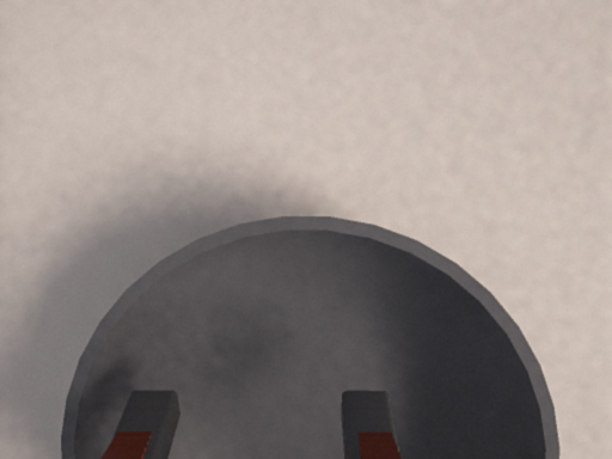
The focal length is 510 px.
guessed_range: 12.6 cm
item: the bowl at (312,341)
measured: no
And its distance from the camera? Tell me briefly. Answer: Estimated at 14.1 cm.
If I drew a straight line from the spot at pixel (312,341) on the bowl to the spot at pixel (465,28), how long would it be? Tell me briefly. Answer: ~9.5 cm
